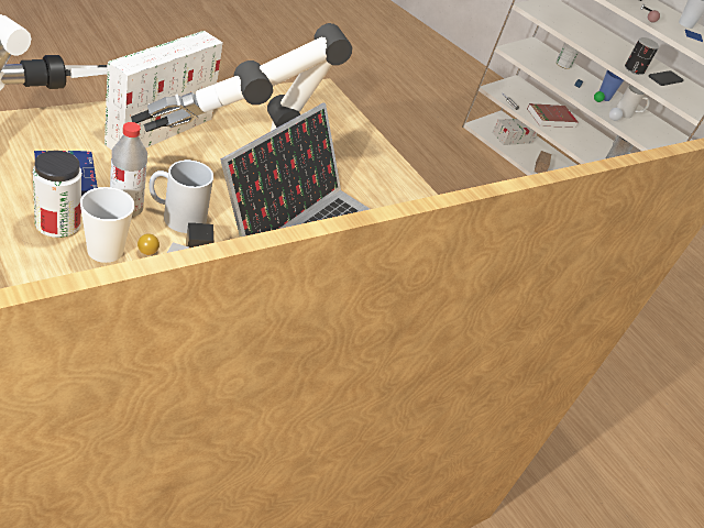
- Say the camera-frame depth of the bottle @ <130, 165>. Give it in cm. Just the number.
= 141.5
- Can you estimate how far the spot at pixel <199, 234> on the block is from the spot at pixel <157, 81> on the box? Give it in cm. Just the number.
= 36
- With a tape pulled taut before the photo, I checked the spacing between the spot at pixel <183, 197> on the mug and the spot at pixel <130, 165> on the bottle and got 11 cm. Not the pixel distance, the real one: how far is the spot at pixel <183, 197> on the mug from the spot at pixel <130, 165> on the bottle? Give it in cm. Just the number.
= 11
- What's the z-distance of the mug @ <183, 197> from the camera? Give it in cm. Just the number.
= 144.1
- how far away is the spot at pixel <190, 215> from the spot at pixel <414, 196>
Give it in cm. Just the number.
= 54.7
